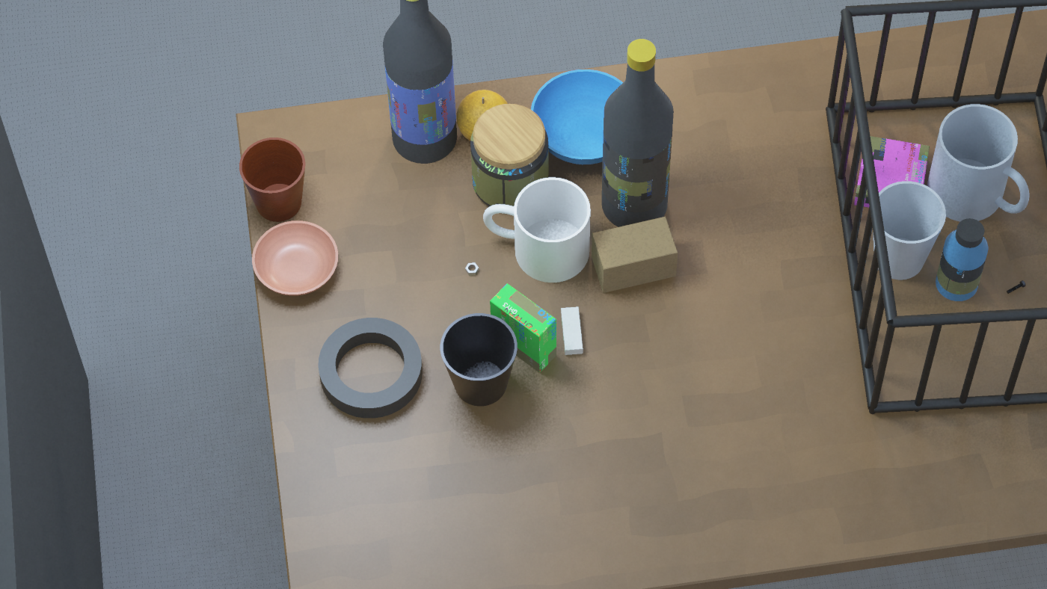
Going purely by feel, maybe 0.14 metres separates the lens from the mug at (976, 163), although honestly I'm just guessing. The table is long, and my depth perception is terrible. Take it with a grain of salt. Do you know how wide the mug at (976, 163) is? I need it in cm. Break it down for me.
Depth ≈ 291.6 cm
Opposite edges: (930, 171), (1014, 154)
Span in pixels = √((1014 − 930)² + (171 − 154)²) = 86 px
Focal length ≈ 2610 px
Actual span = depth × span in pixels ÷ focal length = 291.6 × 86 ÷ 2610 = 9.6 cm
